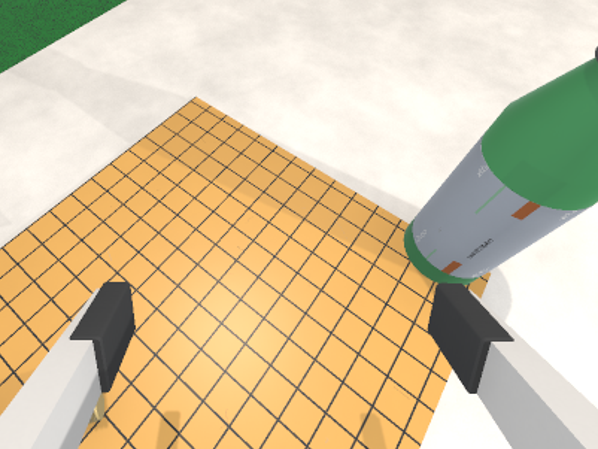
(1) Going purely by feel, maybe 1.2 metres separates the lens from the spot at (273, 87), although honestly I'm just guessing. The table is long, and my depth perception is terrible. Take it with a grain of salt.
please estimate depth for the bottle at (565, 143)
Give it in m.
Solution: About 0.143 metres.
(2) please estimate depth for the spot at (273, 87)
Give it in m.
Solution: 0.314 metres from the camera.
